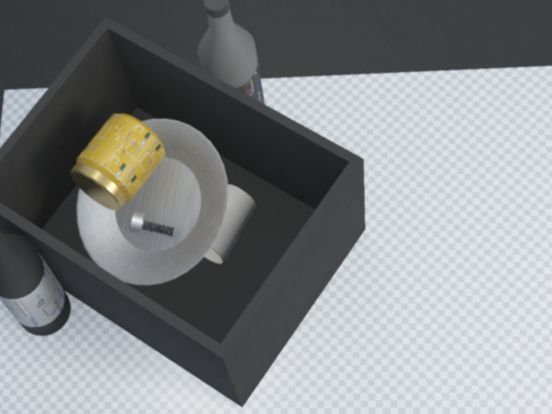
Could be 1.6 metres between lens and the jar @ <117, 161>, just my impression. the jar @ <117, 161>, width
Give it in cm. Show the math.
Depth ≈ 156.0 cm
Edge pixels: (92, 140), (144, 182)
Size in the image = sqrt((144 - 92)^2 + (182 - 140)^2) = 67 px
Focal length ≈ 1220 px
Physical size = depth * size in the image / focal length = 156.0 * 67 / 1220 = 8.6 cm
